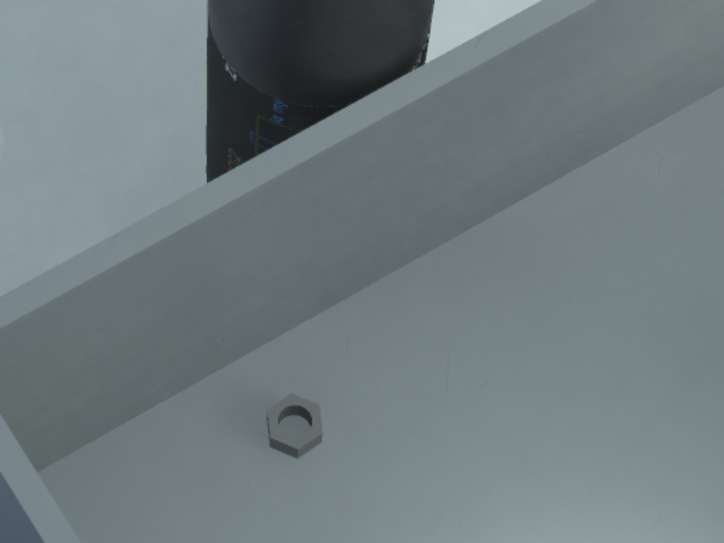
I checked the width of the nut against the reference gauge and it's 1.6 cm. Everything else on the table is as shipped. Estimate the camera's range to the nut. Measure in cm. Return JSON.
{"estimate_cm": 86.2}
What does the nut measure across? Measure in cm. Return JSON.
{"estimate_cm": 1.6}
